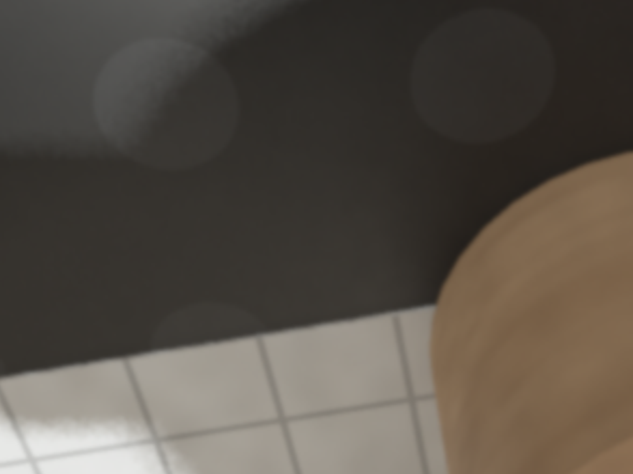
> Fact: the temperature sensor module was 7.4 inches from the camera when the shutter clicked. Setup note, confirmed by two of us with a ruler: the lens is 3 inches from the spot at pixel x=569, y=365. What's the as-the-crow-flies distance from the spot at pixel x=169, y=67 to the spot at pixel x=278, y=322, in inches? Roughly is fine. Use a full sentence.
The vector from the spot at pixel x=169, y=67 to the spot at pixel x=278, y=322 has a length of 1 inch.
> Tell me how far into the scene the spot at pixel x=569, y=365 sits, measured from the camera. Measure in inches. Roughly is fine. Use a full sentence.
The distance from the camera to the spot at pixel x=569, y=365 is 3 inches.
